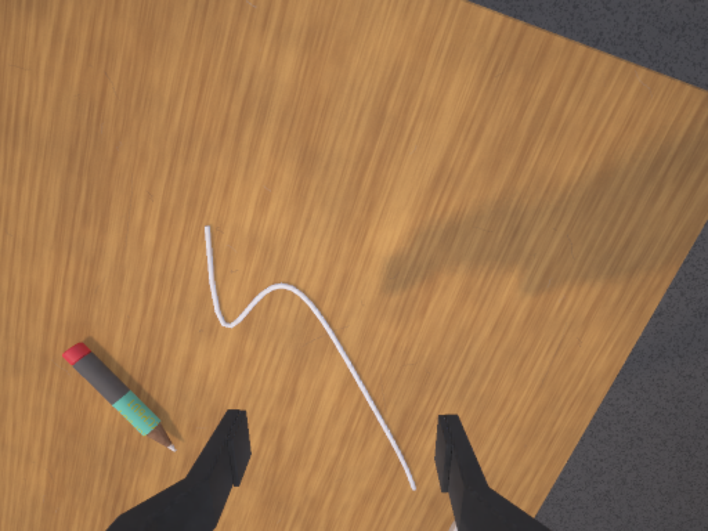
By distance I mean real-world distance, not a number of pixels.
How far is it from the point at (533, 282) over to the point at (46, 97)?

~31.9 cm

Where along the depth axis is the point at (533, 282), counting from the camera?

~22.7 cm

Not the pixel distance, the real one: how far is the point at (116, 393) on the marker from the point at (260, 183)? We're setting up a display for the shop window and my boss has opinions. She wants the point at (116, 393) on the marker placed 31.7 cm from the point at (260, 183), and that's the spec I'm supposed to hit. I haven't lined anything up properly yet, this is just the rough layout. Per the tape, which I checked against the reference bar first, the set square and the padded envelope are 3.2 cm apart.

~17.6 cm

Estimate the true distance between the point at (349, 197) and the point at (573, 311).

~16.2 cm

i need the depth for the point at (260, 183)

~21.9 cm

